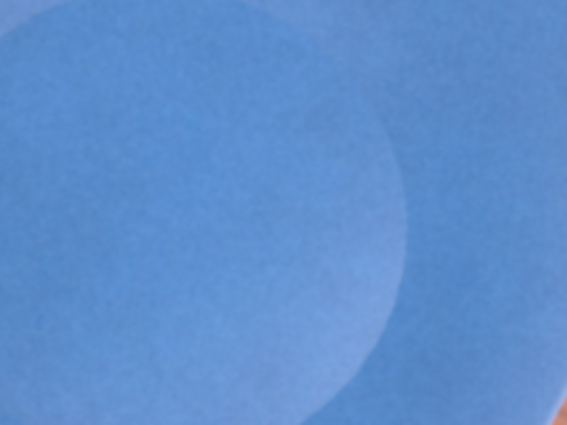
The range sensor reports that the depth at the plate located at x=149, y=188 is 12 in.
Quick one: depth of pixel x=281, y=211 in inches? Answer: 12.3 in
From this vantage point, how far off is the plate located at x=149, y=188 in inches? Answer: 12 in
